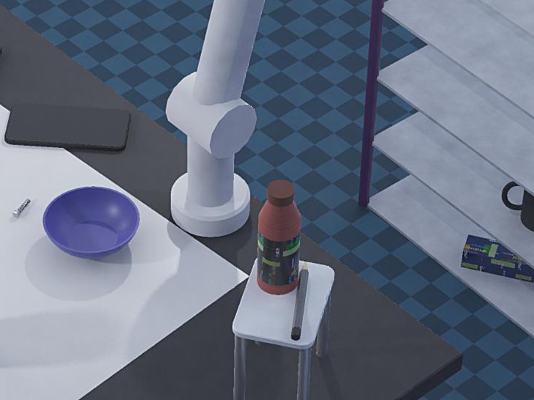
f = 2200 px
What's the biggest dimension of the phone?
about 0.5 feet
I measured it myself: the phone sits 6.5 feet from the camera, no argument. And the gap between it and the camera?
6.5 feet
